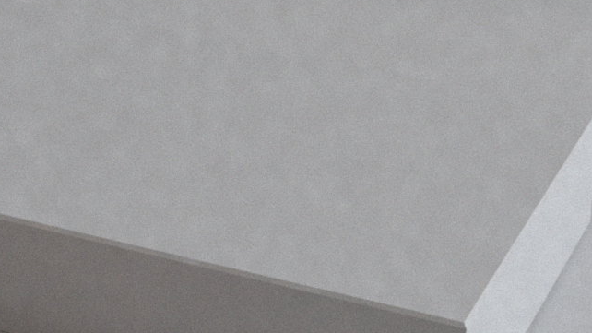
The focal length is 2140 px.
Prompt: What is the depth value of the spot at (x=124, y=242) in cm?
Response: 42.8

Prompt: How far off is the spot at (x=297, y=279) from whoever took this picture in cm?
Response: 41.7

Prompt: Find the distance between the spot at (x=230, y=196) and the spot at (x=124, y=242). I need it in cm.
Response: 2.8

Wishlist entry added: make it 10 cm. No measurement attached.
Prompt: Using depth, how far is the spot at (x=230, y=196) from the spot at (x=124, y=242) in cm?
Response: 2.8

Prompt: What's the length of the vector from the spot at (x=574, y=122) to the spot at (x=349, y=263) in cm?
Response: 8

